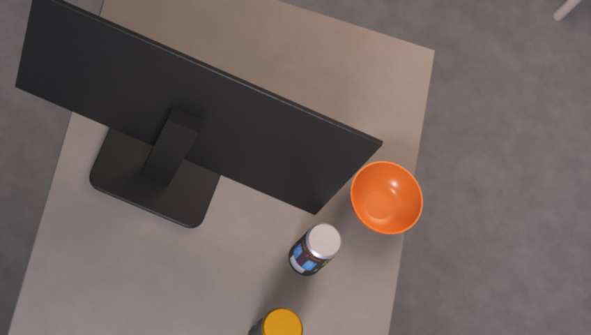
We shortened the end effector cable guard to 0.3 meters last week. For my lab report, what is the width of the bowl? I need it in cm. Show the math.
Depth ≈ 239.3 cm
Endpoints: (350, 197), (421, 197)
Size in the image = 421 − 350 = 71 px
Focal length ≈ 1270 px
Physical size = depth × size in the image ÷ focal length = 239.3 × 71 ÷ 1270 = 13.4 cm
